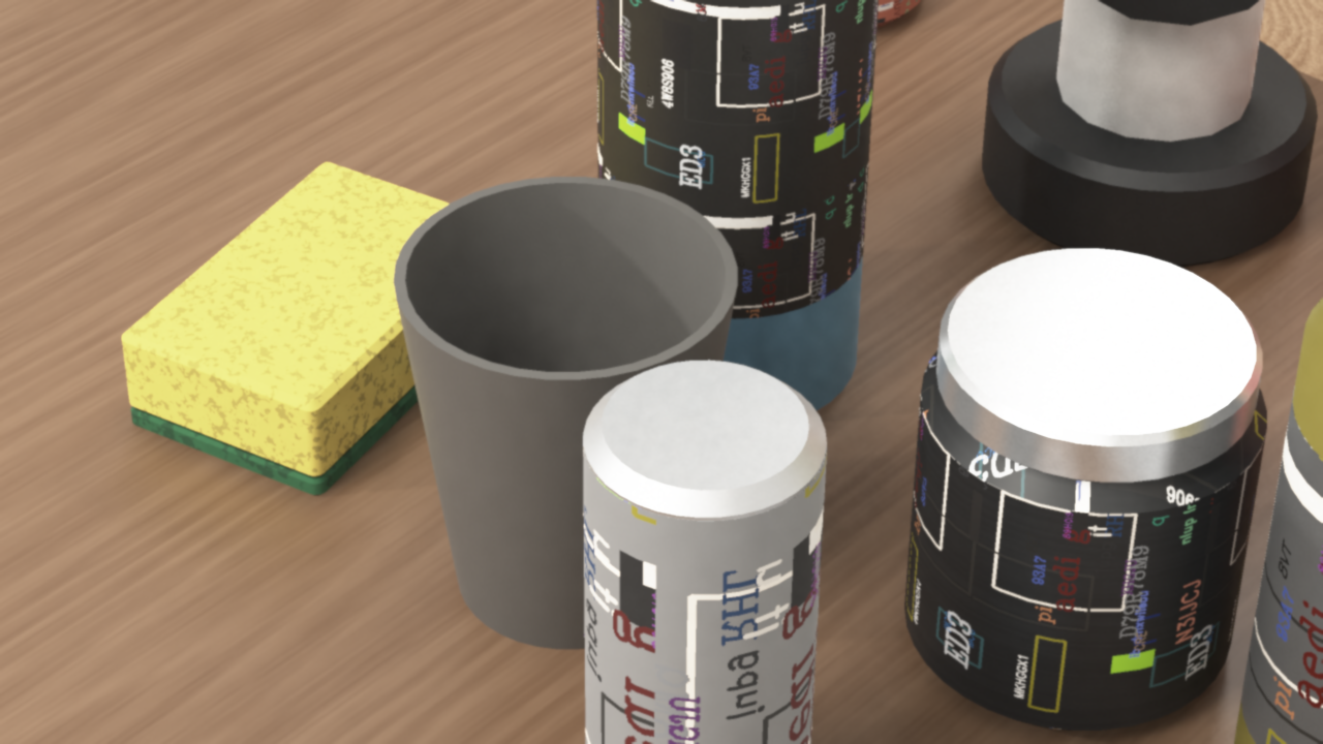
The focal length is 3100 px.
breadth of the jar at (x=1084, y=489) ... 8.3 centimeters
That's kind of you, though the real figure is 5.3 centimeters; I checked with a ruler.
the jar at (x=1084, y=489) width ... 5.3 centimeters
